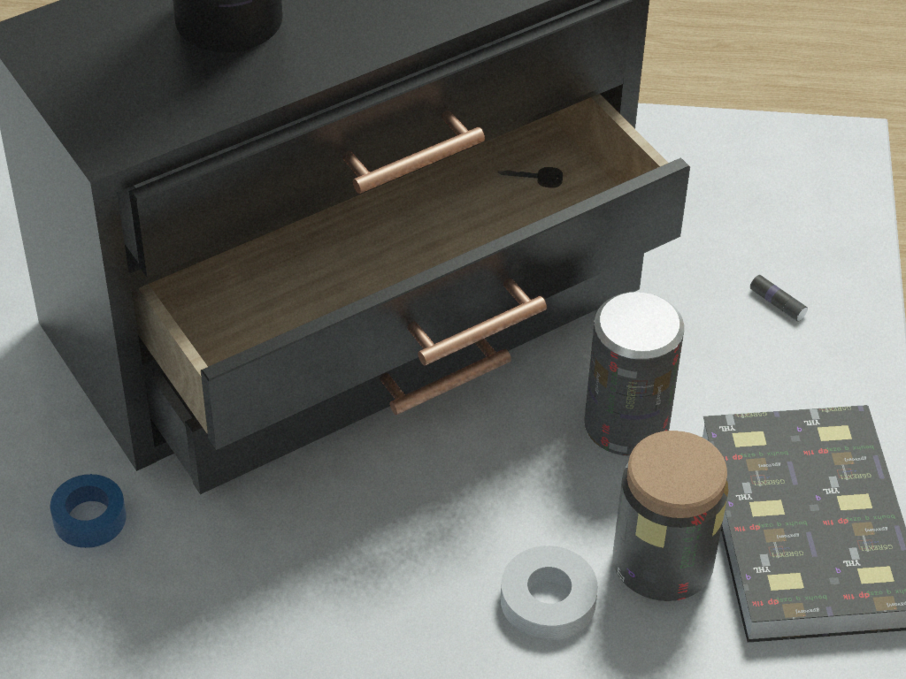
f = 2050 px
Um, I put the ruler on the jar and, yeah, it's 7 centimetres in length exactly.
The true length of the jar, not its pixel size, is 7 centimetres.
